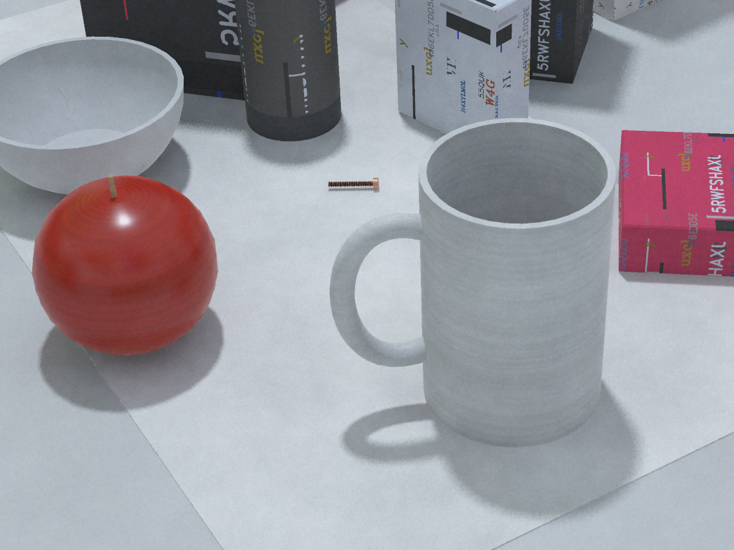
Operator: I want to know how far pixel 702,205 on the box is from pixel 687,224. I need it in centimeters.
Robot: 1.7 cm
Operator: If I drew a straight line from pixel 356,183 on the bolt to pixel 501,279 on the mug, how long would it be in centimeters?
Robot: 20.8 cm
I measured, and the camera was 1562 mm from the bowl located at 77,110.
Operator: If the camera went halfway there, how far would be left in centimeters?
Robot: 78.1 cm
